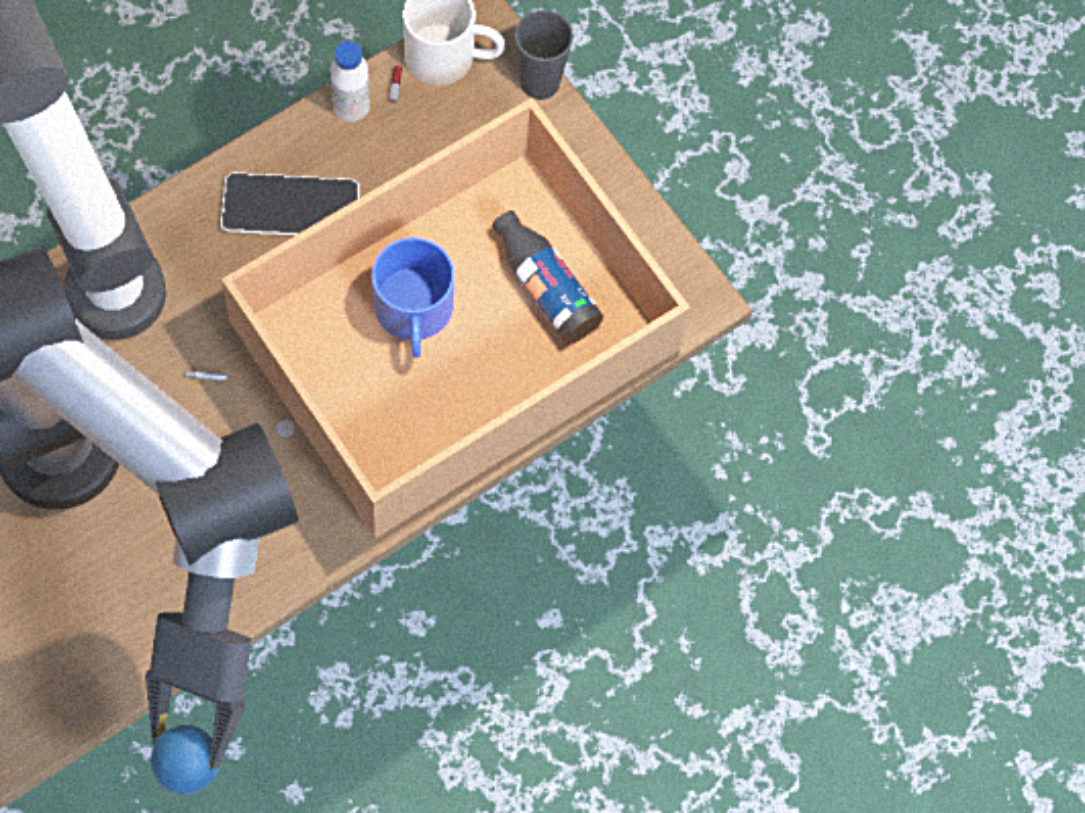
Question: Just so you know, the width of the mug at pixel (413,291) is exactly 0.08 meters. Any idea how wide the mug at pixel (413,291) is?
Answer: The span of the mug at pixel (413,291) from edge to edge is 0.08 meters.

